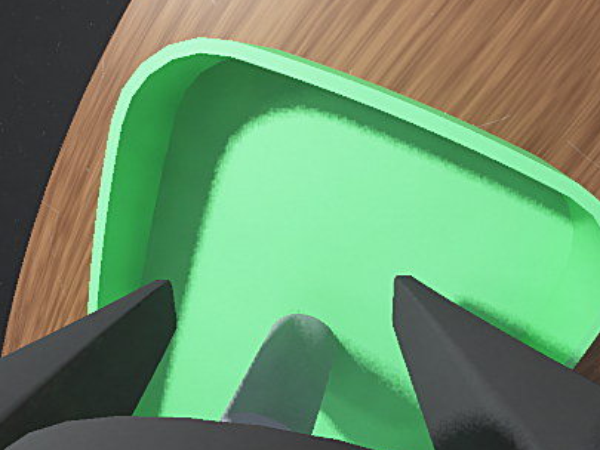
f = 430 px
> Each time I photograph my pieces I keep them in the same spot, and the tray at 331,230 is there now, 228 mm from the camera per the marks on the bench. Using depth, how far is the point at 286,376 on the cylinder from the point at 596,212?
Approximately 157 mm.
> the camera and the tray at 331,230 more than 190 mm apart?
Yes.
